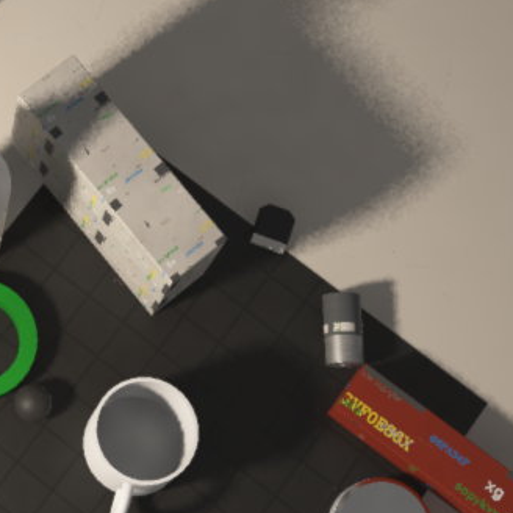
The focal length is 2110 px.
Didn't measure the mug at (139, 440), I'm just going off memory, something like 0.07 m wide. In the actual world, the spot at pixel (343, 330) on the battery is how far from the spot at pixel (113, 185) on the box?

Close to 0.26 m.

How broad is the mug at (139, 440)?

Just about 0.1 m.

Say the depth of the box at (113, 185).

It's roughly 1.75 m from the lens.

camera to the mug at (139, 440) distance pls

About 1.83 m from the camera.

